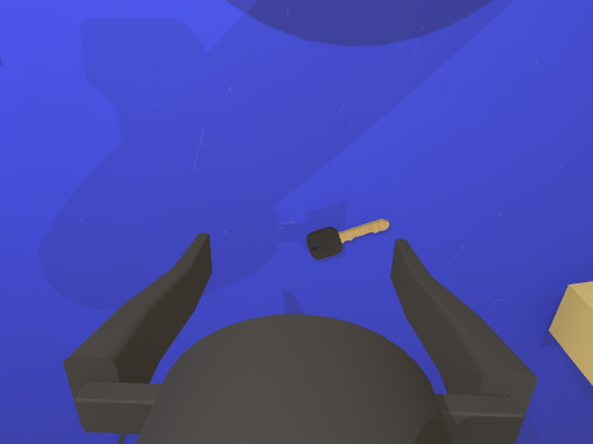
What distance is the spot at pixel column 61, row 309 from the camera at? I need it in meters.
I'd say 0.253 m.
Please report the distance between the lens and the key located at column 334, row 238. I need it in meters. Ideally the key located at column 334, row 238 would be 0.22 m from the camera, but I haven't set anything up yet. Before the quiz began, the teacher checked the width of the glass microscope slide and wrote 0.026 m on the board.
Maybe 0.236 m.
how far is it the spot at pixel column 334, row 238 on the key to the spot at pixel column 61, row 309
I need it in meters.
I get 0.186 m.
